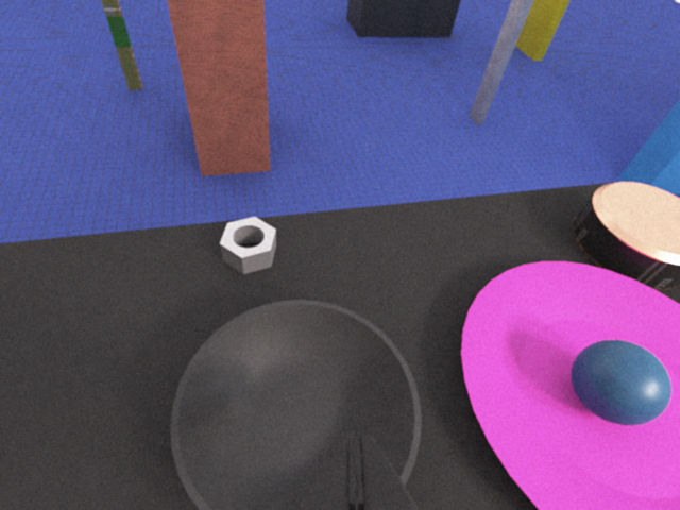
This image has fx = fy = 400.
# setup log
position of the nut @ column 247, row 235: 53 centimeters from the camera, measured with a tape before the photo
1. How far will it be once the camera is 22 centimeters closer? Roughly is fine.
That comes to 31 centimeters.
